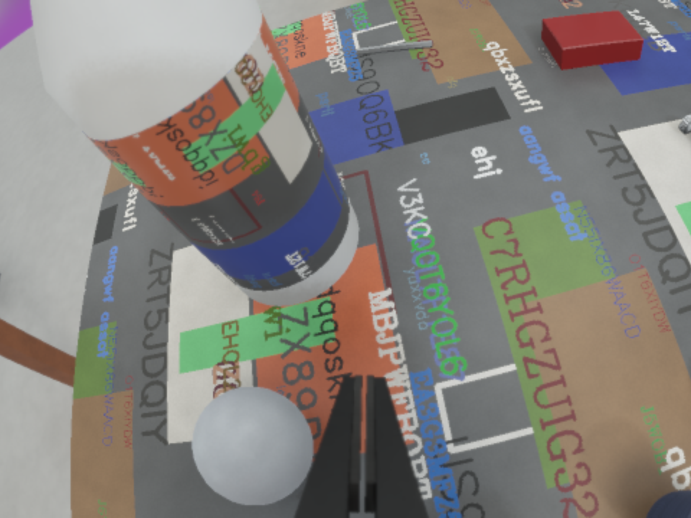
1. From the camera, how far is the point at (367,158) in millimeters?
214 millimeters
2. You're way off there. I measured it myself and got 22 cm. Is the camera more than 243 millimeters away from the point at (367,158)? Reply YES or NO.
NO
